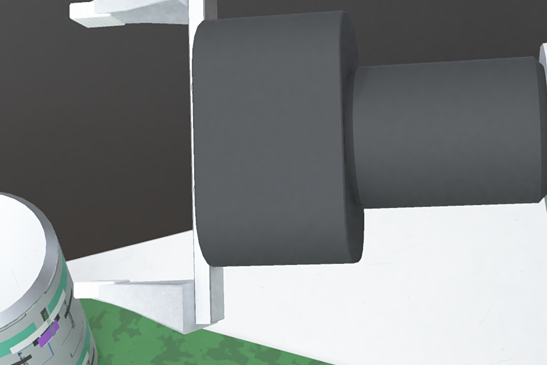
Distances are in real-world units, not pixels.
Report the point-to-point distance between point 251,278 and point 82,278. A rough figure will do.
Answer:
9 centimetres
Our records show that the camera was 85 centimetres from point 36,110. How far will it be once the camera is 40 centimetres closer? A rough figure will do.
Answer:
45 centimetres
